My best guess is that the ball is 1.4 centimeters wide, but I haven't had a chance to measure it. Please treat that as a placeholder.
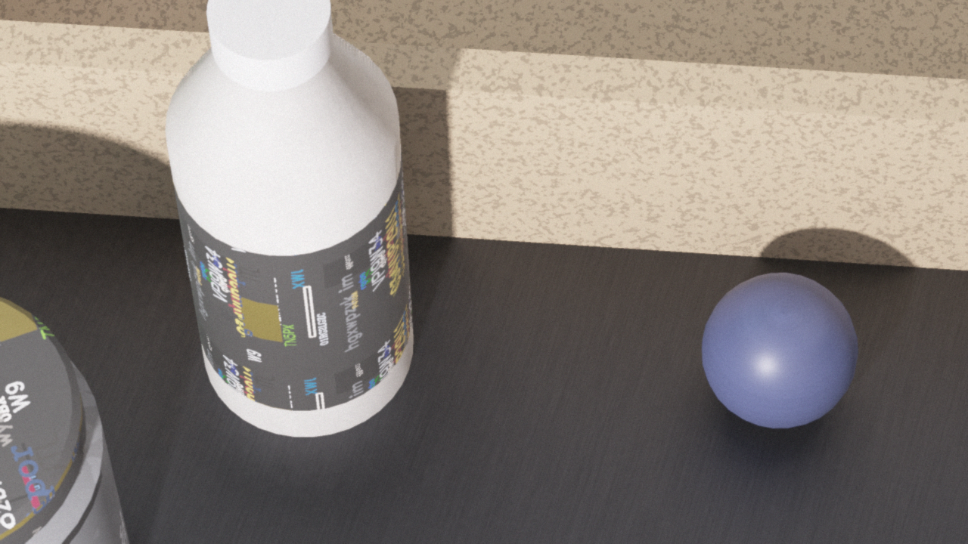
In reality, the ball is 4.2 centimeters wide.
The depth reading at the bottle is 84.1 centimeters.
